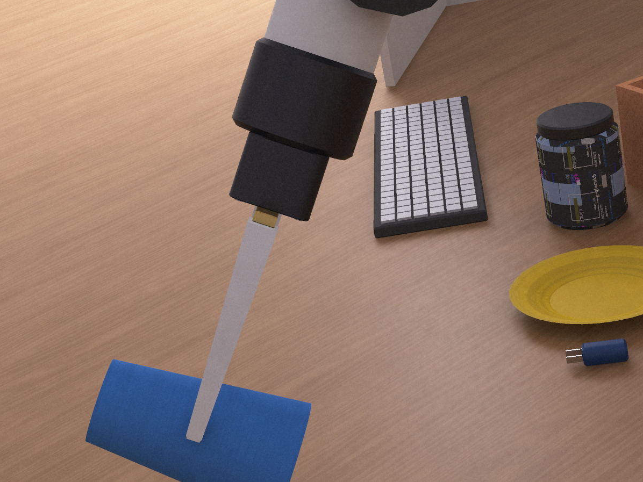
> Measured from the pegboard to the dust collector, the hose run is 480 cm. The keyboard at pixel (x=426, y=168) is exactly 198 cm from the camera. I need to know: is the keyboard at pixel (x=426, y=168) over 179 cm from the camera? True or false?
True.
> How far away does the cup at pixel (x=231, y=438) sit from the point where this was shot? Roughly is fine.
86 cm.
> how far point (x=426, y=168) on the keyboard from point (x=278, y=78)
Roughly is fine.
115 cm.
